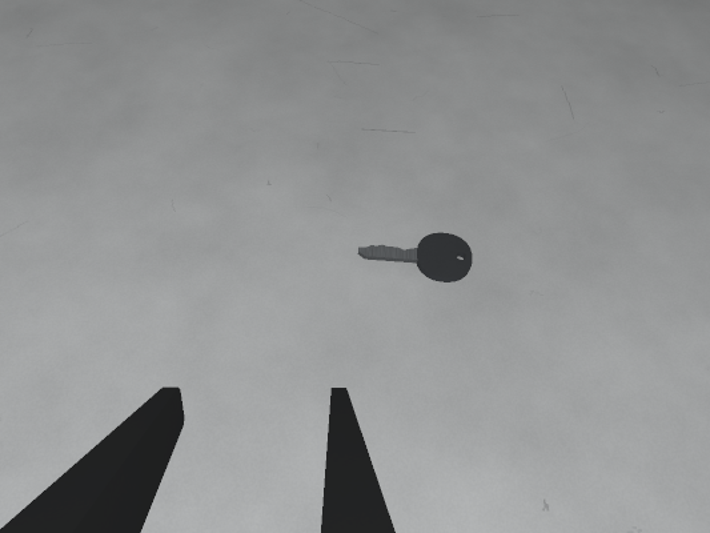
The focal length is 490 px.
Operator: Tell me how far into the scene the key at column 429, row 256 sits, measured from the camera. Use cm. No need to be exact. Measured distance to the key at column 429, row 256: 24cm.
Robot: 24cm
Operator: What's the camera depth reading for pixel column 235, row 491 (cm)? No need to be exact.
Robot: 18cm
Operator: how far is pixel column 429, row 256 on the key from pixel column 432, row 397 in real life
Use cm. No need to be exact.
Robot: 7cm
